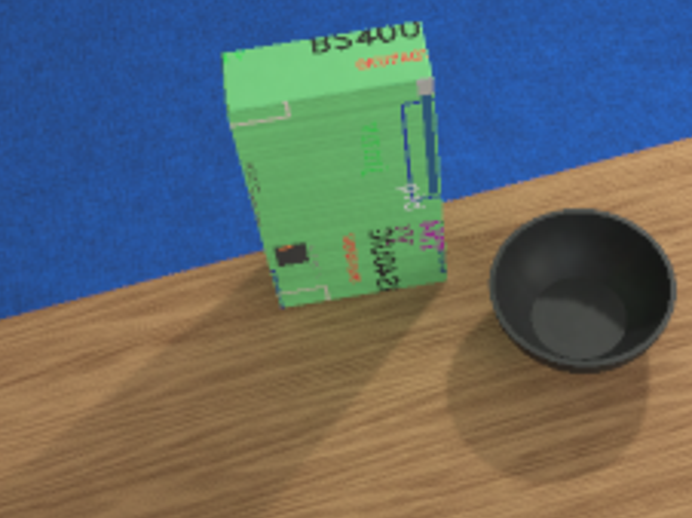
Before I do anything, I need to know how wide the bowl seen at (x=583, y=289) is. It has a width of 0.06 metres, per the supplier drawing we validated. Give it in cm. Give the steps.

Actual size = 6.0 cm (from the question)
No estimate is needed, so the answer is 6.0 cm.
